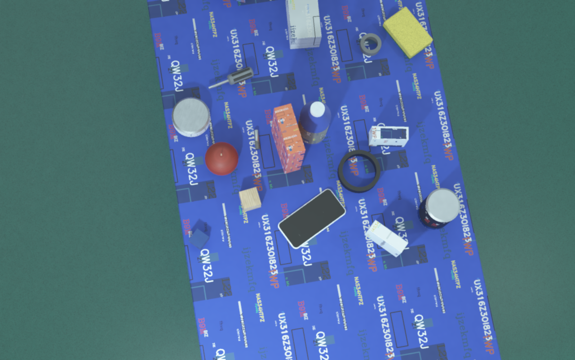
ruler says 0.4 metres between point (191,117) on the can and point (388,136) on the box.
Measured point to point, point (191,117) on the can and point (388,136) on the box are 0.4 metres apart.
